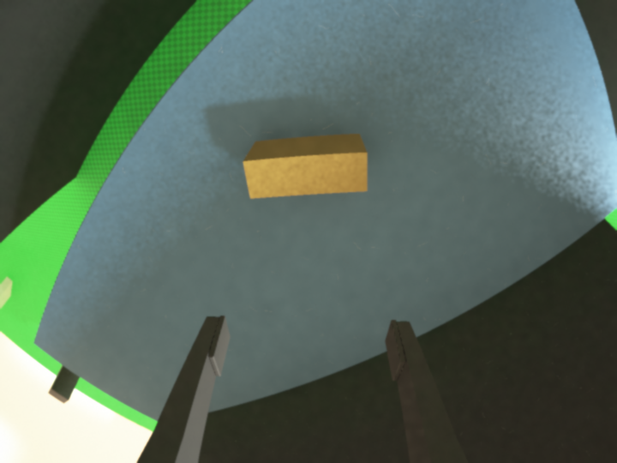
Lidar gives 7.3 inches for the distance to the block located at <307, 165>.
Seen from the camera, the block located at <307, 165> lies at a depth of 7.3 inches.
